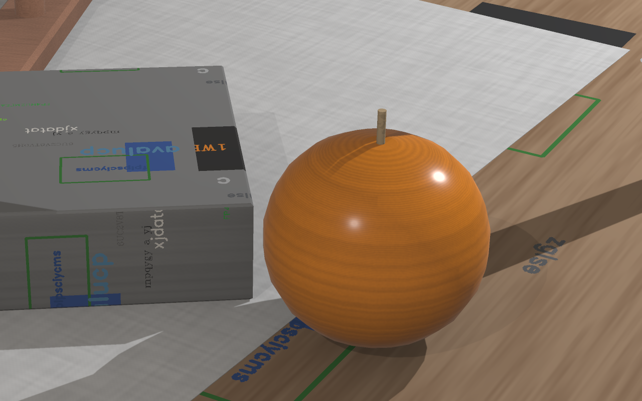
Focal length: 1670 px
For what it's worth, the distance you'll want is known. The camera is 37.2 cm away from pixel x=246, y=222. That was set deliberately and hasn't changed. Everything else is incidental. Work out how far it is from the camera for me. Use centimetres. 37.2 cm.
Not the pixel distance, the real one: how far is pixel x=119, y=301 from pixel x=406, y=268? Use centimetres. Around 7.4 cm.
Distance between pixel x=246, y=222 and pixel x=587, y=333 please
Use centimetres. Around 8 cm.
